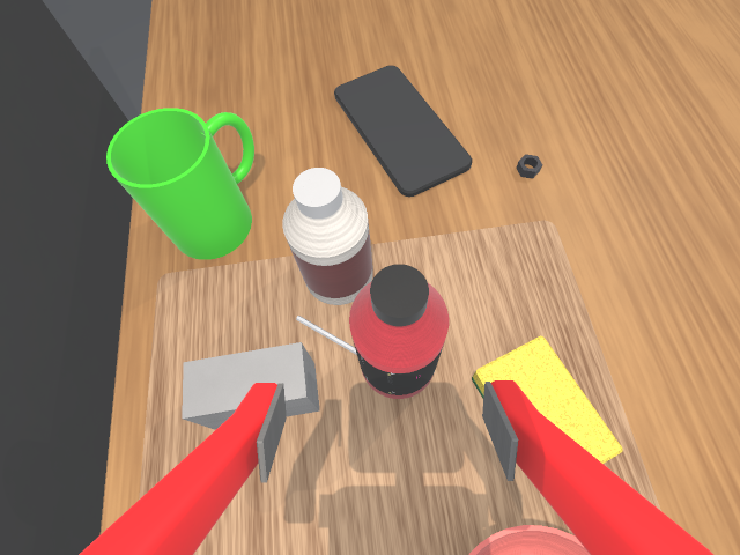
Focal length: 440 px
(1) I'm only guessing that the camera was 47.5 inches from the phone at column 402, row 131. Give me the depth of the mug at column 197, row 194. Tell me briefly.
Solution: The mug at column 197, row 194 sits about 12.9 inches away.
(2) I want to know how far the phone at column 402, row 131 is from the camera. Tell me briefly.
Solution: Estimated at 17.4 inches.
